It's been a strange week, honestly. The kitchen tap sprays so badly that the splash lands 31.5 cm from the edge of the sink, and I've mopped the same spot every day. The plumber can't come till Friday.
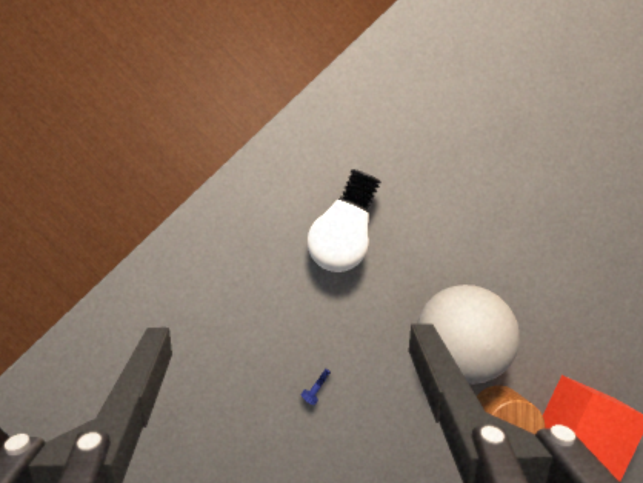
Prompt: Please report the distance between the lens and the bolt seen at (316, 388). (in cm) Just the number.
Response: 41.5

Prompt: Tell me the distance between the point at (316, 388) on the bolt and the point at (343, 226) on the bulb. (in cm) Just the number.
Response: 13.8

